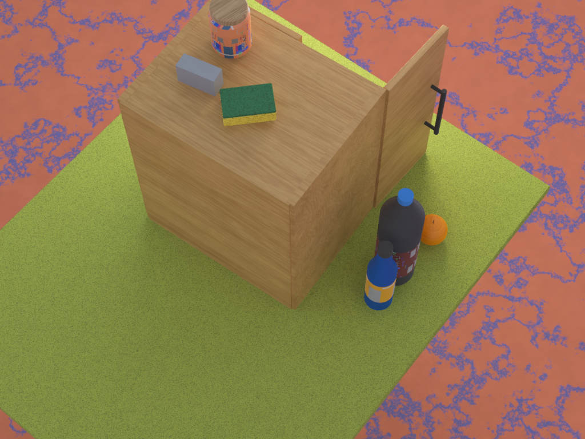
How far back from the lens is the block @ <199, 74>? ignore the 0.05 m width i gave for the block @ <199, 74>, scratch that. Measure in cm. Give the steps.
True size ≈ 5.2 cm
Edge pixels: (194, 87), (204, 61)
Size in pixels = √((204 − 194)² + (87 − 61)²) = 28 px
Focal length ≈ 1100 px
Distance = focal length × true size ÷ size in pixels = 1100 × 5.2 ÷ 28 = 204.3 cm
